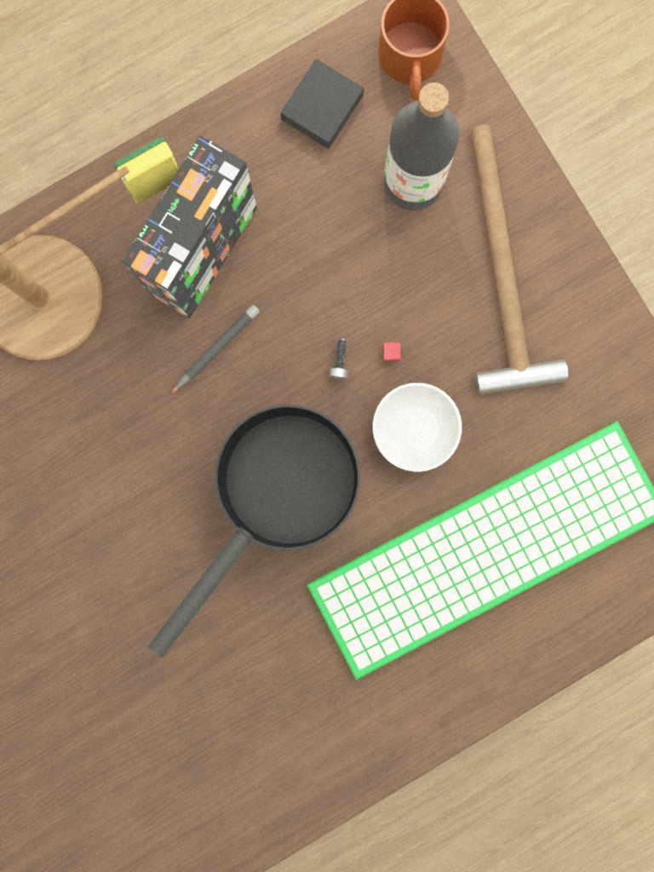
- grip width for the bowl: 0.11 m
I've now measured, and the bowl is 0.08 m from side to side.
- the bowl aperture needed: 0.08 m
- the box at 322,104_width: 0.06 m
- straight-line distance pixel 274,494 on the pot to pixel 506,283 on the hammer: 0.29 m
